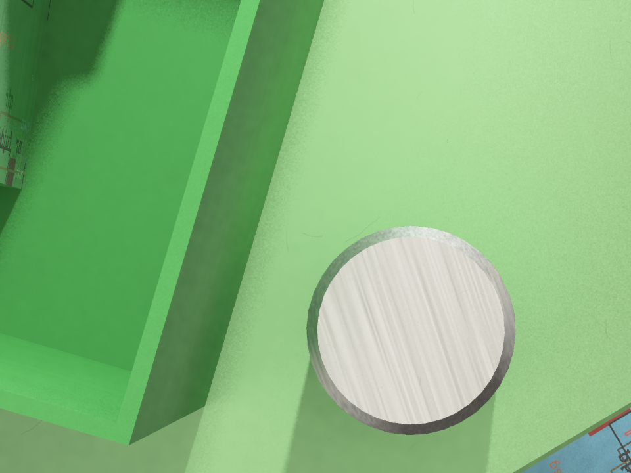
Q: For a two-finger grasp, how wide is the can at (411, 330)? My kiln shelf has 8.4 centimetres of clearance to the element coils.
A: about 7.4 centimetres
